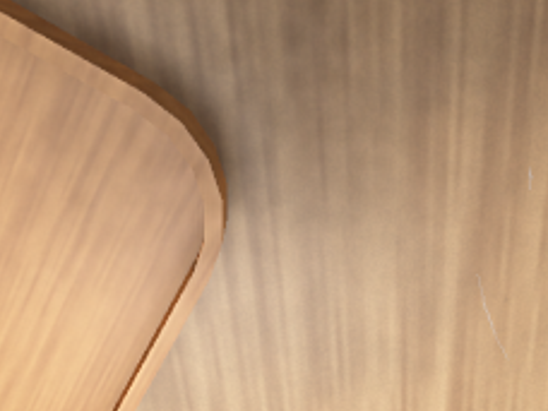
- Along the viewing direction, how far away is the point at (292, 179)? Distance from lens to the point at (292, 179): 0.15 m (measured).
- It's 0.15 m away.
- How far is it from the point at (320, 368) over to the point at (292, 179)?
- Straight line: 0.056 m.
